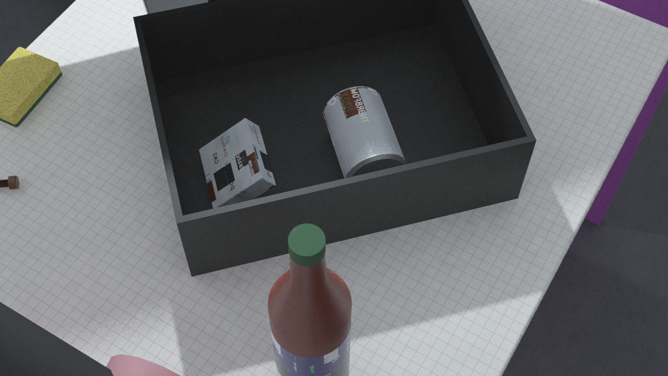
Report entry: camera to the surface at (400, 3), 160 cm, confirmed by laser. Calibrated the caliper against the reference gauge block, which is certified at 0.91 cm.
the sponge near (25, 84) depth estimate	155.6 cm
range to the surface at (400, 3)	160 cm
